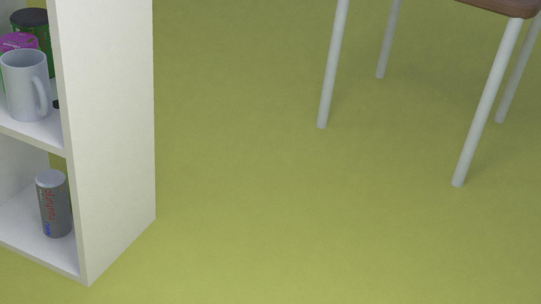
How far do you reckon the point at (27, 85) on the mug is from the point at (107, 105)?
Somewhere around 0.122 m.
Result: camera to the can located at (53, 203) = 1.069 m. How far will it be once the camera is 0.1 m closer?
That comes to 0.969 m.
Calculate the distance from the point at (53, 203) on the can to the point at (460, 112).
Straight line: 1.167 m.
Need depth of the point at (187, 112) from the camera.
1.563 m.
